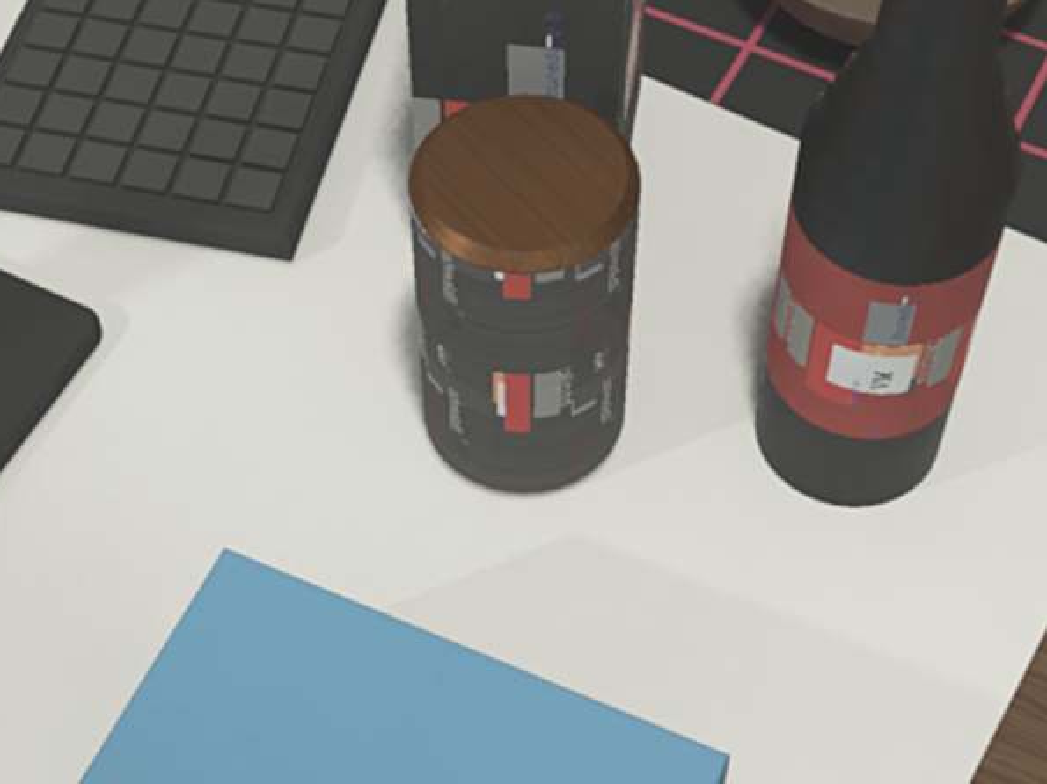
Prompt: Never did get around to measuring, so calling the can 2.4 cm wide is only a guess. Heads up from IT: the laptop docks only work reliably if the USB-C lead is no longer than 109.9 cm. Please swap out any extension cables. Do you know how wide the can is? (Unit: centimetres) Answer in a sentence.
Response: The width of the can is 6.3 cm.

